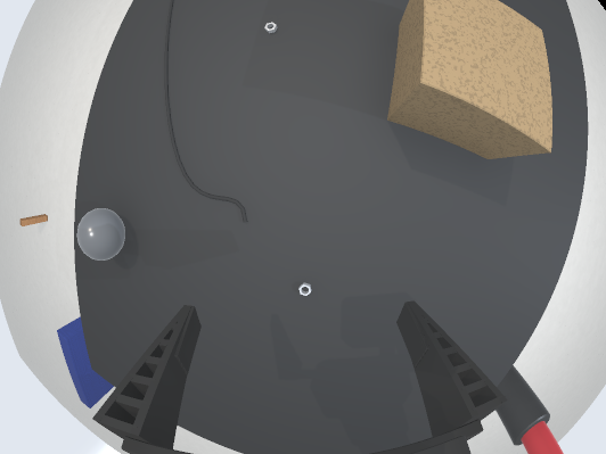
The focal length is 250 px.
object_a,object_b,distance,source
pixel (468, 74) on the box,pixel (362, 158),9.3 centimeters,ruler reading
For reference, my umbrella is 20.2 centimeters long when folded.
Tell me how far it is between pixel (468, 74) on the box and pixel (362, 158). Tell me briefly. The answer is 9.3 centimeters.
